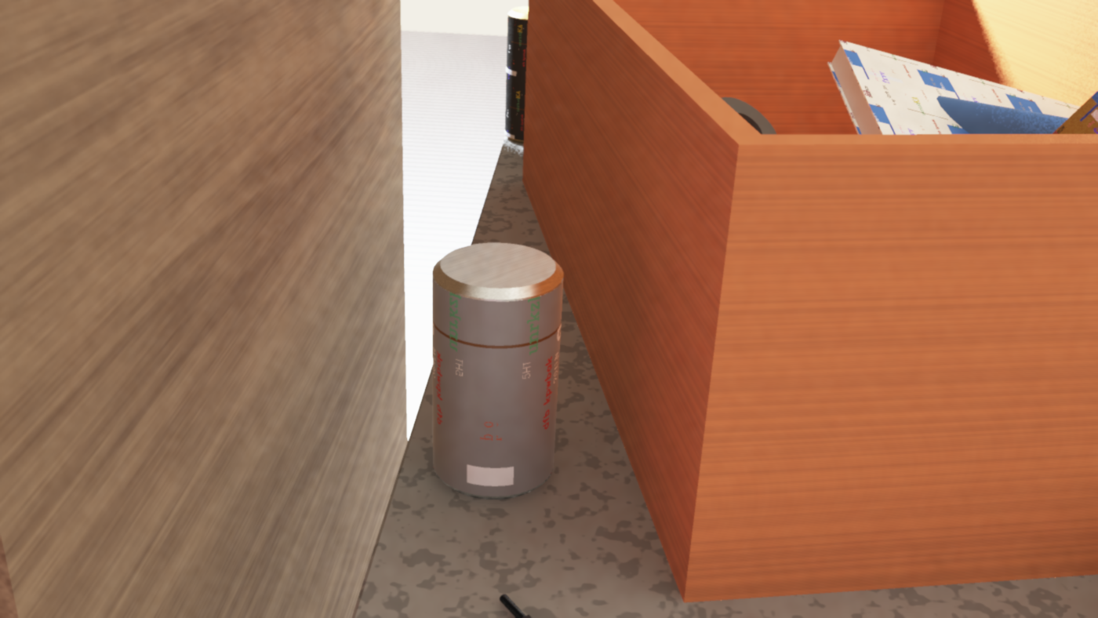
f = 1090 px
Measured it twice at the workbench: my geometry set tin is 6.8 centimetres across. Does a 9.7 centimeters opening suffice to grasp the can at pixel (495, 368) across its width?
Yes
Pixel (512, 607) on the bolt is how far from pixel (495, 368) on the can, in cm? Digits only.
11.4
